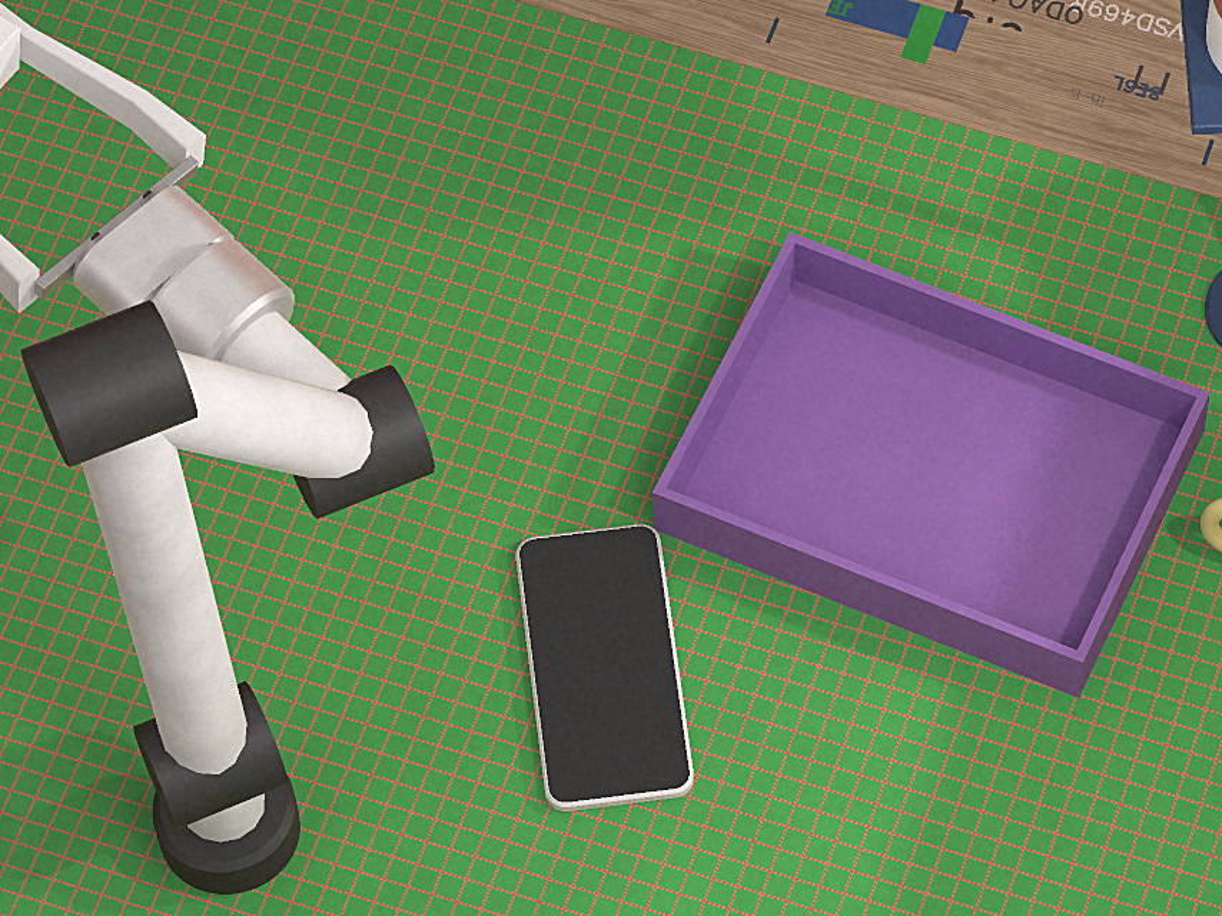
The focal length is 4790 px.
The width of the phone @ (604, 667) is 0.08 m.
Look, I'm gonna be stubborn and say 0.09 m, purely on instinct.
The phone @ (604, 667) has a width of 0.08 m.
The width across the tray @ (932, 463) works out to 0.25 m.
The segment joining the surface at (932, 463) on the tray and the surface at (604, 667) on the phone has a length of 0.21 m.
